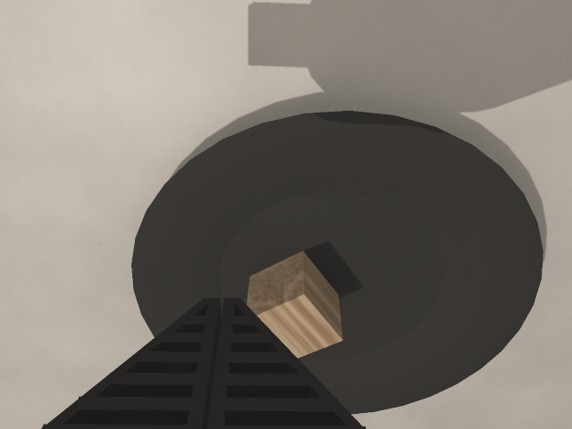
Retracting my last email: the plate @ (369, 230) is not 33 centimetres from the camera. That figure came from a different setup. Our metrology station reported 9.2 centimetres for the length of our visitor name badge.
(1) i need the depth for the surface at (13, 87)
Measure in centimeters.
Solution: approx. 21.3 cm
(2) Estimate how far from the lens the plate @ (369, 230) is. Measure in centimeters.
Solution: approx. 25 cm
